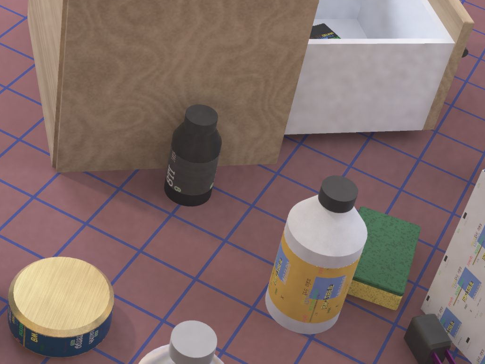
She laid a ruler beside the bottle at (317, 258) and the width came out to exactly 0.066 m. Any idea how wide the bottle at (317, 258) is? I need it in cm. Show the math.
Physical size ≈ 6.6 cm, as given
Answer: 6.6 cm
